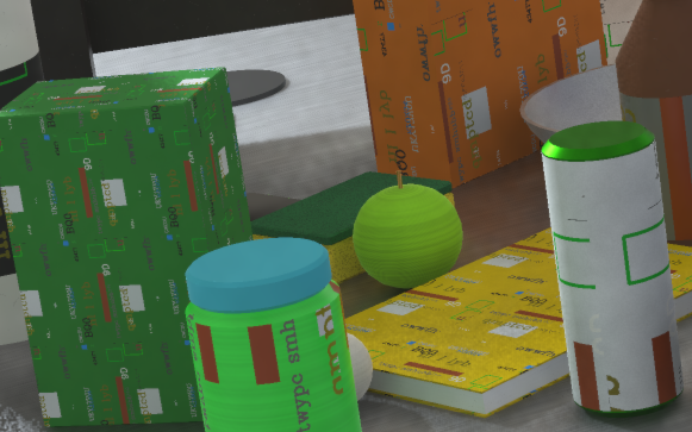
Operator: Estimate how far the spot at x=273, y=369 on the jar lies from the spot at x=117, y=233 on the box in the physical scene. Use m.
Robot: Approximately 0.16 metres.
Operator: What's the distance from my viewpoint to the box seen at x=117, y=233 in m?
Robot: Roughly 1.39 metres from the viewpoint.
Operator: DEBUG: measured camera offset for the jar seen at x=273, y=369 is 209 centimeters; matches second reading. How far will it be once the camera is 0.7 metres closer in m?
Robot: It works out to 1.39 metres.
